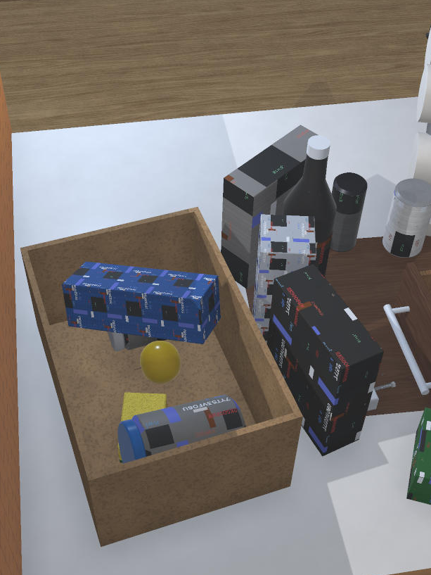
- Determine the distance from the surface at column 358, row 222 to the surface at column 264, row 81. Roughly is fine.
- about 1.83 meters
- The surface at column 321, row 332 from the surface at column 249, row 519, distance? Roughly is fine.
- about 0.26 meters
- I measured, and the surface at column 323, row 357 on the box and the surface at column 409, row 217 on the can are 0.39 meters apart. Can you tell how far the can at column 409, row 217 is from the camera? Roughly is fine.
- about 1.33 meters
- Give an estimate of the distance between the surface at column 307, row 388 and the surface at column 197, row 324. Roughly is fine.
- about 0.17 meters
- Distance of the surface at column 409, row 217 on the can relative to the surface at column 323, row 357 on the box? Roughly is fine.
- 0.39 meters
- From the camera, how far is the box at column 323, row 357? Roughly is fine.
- about 1.03 meters
